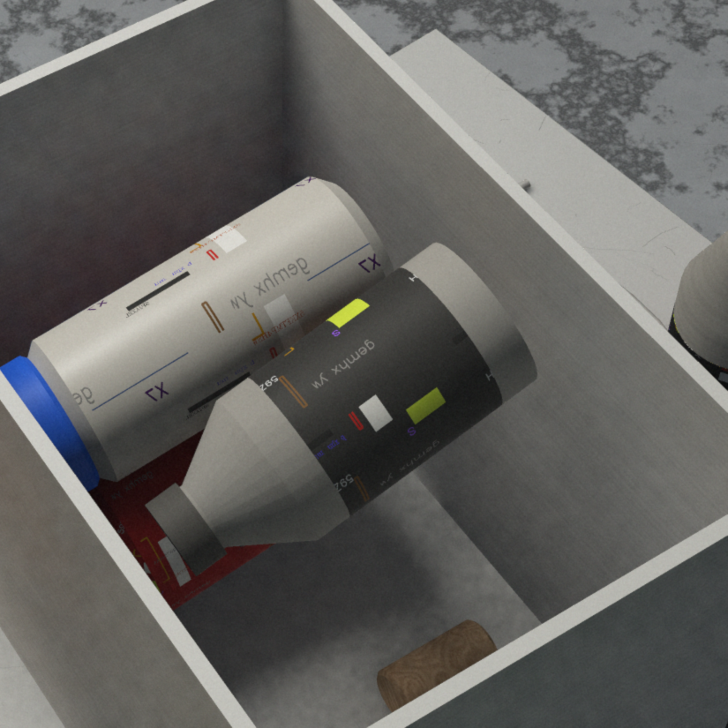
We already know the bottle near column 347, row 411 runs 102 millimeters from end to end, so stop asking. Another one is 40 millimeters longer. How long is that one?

142 millimeters

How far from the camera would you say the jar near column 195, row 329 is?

544 millimeters

